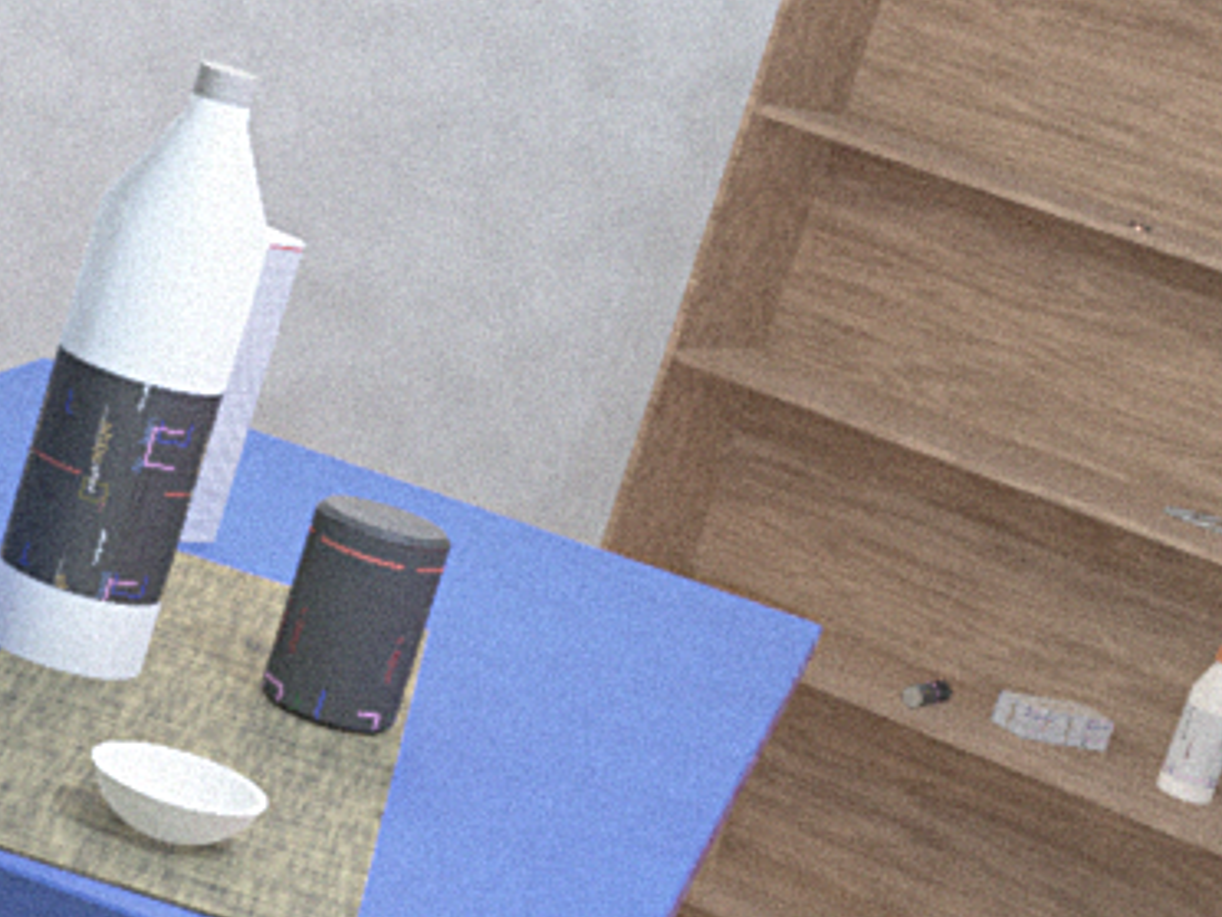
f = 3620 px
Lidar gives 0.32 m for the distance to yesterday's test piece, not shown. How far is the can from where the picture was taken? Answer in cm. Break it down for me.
Physical size ≈ 12.0 cm
Edges: (319, 725), (390, 506)
Size in pixels = √((390 - 319)² + (725 - 506)²) = 230 px
Depth = focal length · physical size / size in pixels = 3620 · 12.0 / 230 = 188.9 cm
